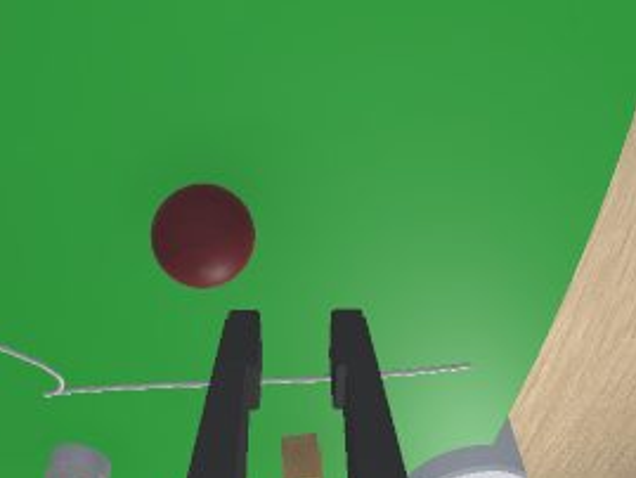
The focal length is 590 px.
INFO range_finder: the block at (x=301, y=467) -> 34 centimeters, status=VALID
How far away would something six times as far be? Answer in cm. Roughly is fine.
204 centimeters
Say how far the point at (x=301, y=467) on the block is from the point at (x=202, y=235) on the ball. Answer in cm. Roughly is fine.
19 centimeters
